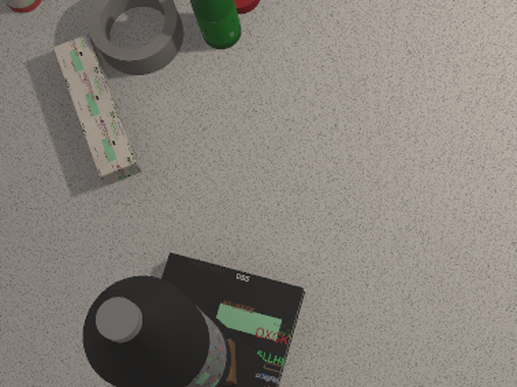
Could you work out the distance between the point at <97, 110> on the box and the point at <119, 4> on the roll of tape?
Going straight from the point at <97, 110> on the box to the point at <119, 4> on the roll of tape covers 14 cm.

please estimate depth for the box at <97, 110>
The box at <97, 110> is at a depth of 122 cm.

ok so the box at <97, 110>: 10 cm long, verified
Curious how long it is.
The longest visible dimension of the box at <97, 110> is 10 cm.

